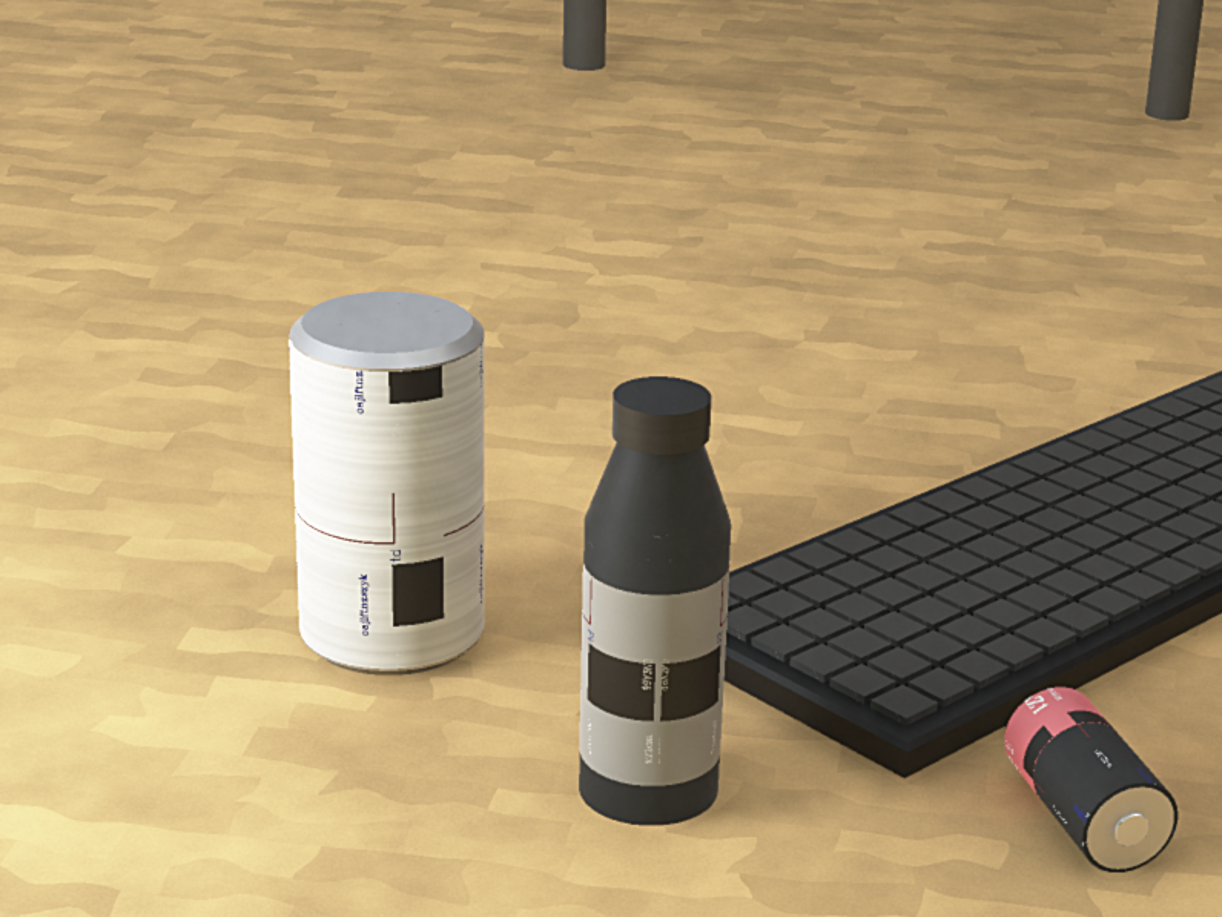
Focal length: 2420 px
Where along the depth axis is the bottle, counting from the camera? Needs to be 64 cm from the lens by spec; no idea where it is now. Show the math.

Physical span ≈ 4.5 cm
Endpoints: (582, 599), (726, 603)
Span in pixels = sqrt((726 - 582)^2 + (603 - 599)^2) = 144 px
Depth = focal length * physical span / span in pixels = 2420 * 4.5 / 144 = 75.6 cm
